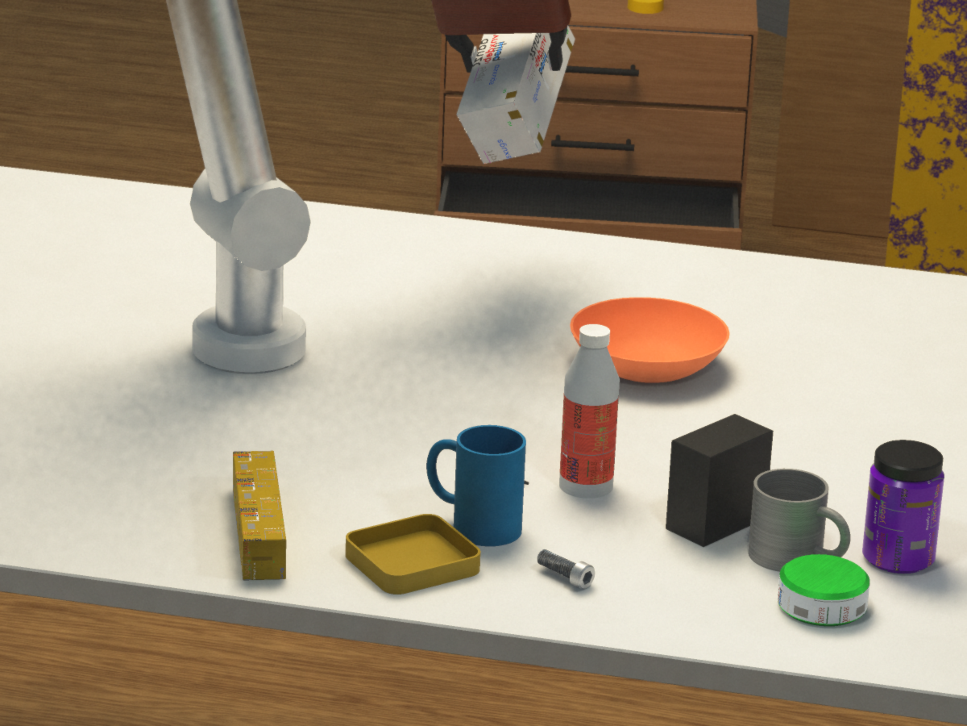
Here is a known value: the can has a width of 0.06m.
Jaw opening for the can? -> 0.06m
